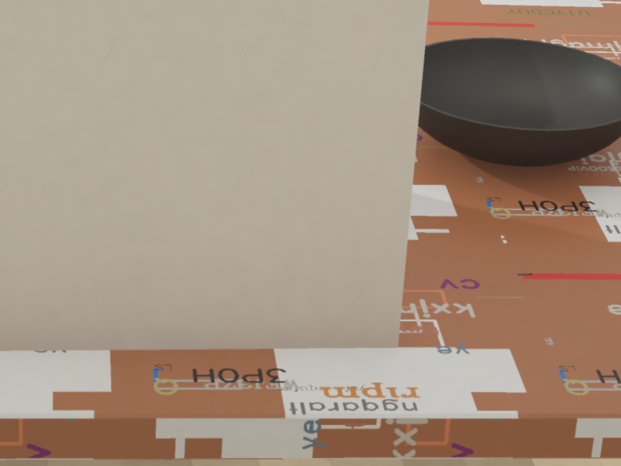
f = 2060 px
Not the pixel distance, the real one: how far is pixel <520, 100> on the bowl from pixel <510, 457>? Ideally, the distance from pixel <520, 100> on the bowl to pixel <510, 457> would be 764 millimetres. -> 465 millimetres
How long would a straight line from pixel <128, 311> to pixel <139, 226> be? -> 55 millimetres
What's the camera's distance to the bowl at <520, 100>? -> 1582 millimetres
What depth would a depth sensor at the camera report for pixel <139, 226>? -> 1177 millimetres
